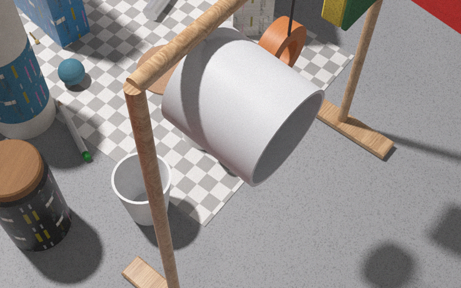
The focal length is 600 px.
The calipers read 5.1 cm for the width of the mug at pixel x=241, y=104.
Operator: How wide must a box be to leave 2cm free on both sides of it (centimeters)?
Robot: 9.1cm
